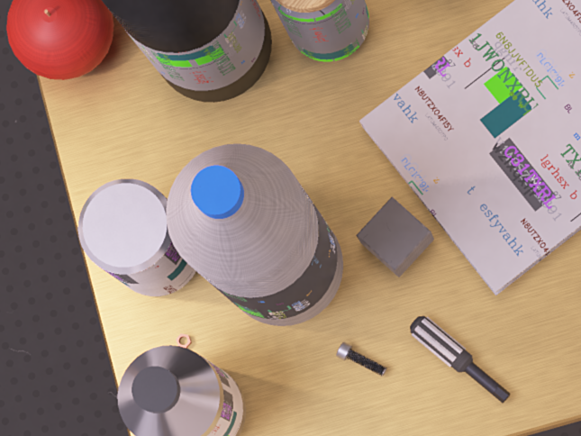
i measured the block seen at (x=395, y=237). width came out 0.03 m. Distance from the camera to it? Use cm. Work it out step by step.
True size ≈ 3.0 cm (your figure)
Edge pixels: (373, 216), (417, 257)
Size in pixels = √((417 - 373)² + (257 - 216)²) = 60 px
Focal length ≈ 2390 px
Distance from the camera = focal length × true size / size in pixels = 2390 × 3.0 / 60 = 119.5 cm
